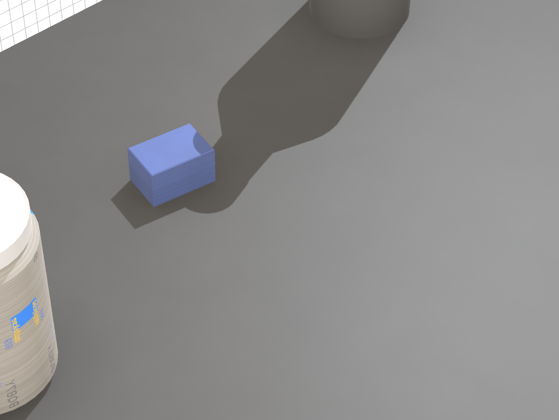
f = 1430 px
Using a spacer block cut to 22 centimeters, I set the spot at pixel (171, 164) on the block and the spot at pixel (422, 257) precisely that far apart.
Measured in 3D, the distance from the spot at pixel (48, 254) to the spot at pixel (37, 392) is 15 centimeters.
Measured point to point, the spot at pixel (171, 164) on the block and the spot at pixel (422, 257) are 22 centimeters apart.
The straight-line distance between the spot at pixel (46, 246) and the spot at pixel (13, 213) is 21 centimeters.
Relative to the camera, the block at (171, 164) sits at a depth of 118 centimeters.
